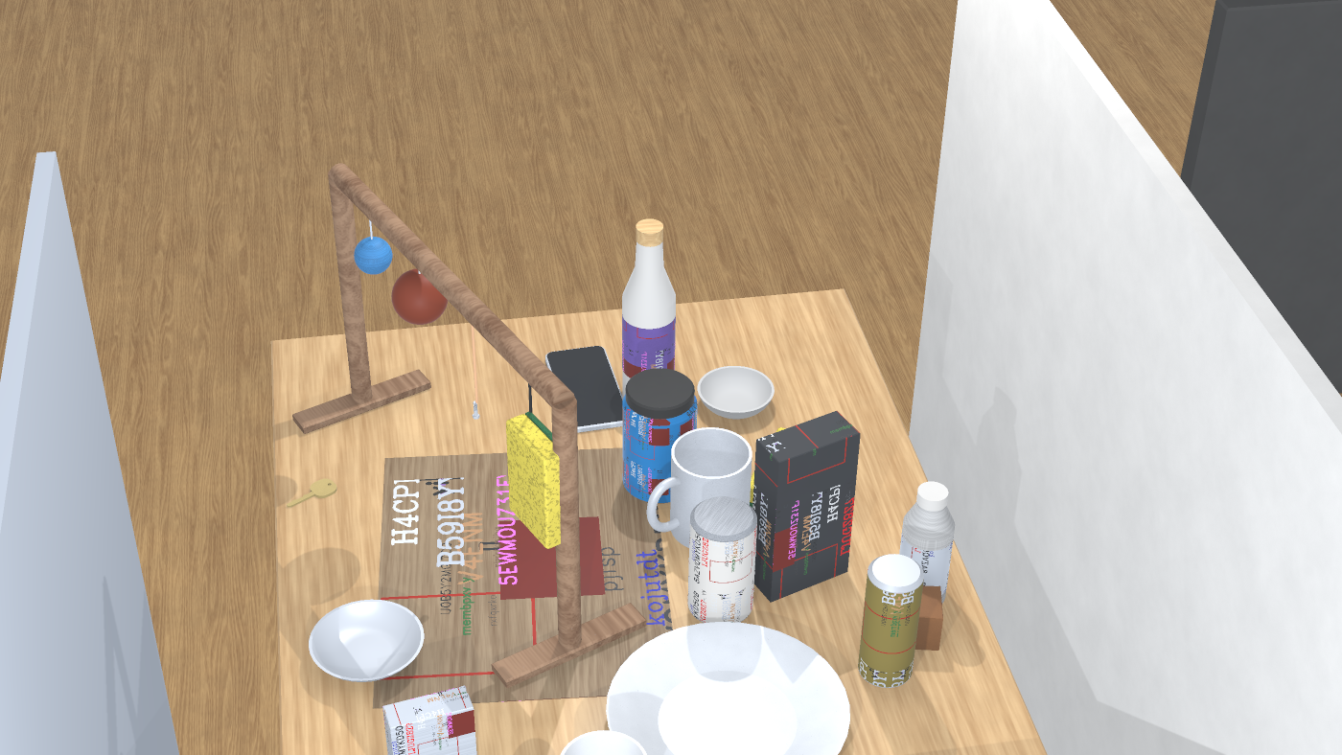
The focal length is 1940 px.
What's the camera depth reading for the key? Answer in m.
2.1
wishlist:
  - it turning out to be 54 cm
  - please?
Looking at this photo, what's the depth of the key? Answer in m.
2.1
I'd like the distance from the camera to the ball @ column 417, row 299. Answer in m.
1.92
